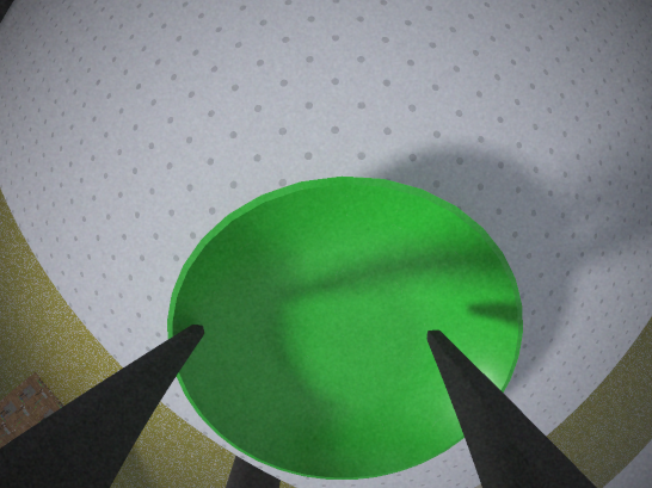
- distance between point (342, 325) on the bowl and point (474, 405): 92mm
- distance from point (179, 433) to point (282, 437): 1399mm
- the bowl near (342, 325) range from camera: 154mm
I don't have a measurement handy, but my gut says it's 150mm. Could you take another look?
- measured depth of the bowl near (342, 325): 154mm
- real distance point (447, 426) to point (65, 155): 311mm
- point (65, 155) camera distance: 142mm
